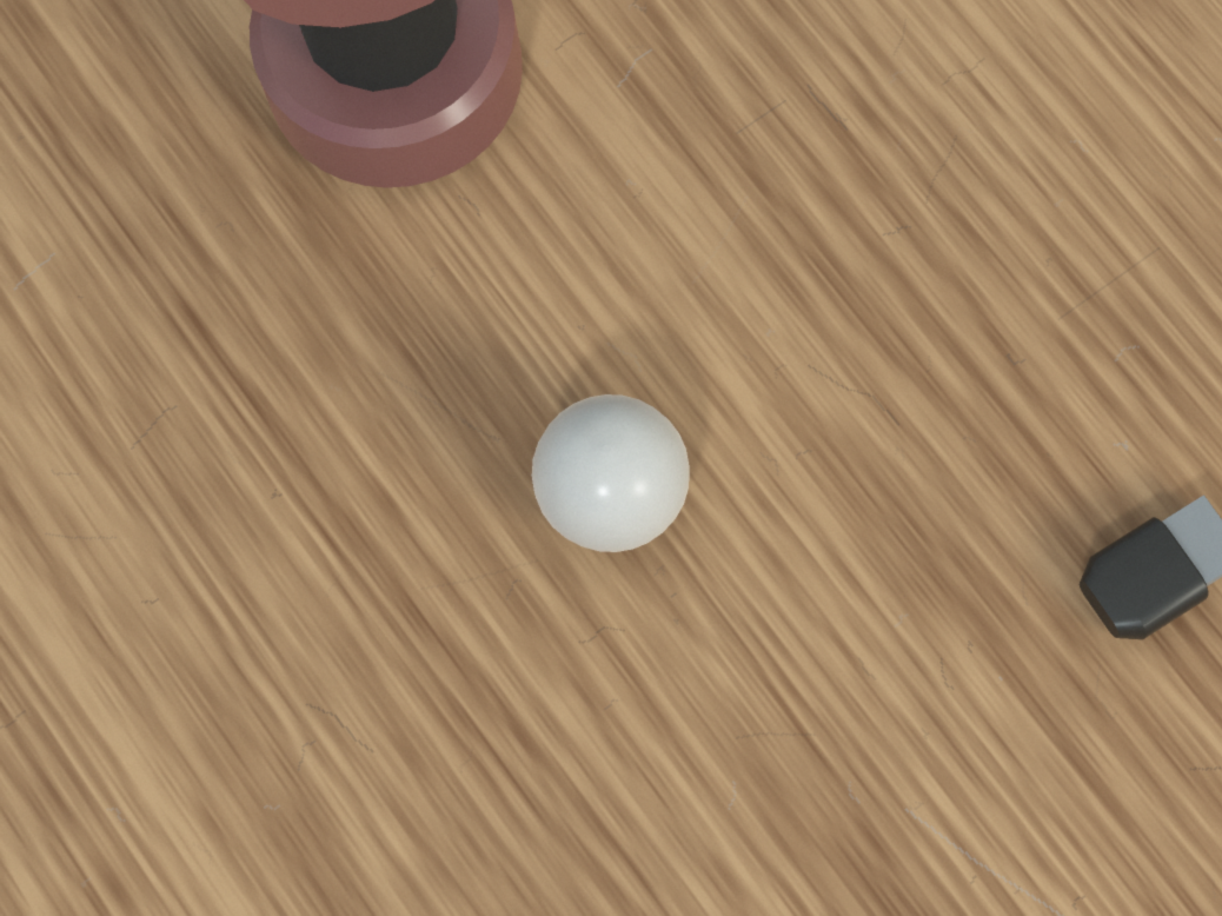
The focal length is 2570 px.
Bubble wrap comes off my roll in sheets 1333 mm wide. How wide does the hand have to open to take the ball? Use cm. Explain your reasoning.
Distance from the camera ≈ 68.9 cm
Edges: (532, 473), (689, 473)
Span in the image = 689 − 532 = 157 px
Actual span = distance from the camera × span in the image ÷ focal length = 68.9 × 157 ÷ 2570 = 4.2 cm
